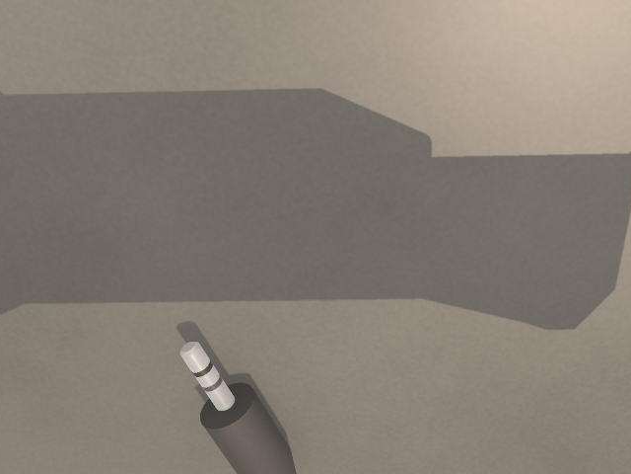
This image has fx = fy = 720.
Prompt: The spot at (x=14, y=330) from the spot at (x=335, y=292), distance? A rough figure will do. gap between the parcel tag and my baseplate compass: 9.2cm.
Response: 6cm.

